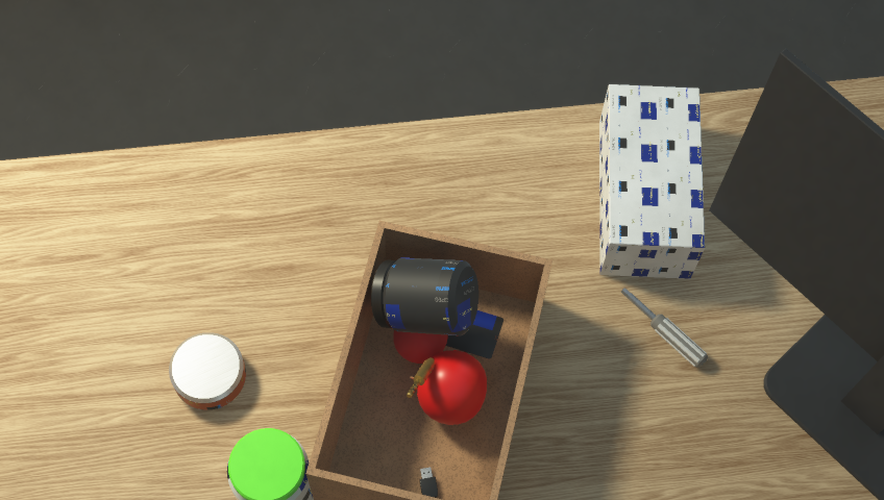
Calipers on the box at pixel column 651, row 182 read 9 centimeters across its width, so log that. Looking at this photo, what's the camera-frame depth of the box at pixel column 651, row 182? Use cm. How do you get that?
Physical span = 9.0 cm (given)
Opposite edges: (599, 181), (702, 181)
Span in pixels = 702 - 599 = 103 px
Focal length: about 1380 px
Depth = focal length * physical span / span in pixels = 1380 * 9.0 / 103 = 120.6 cm
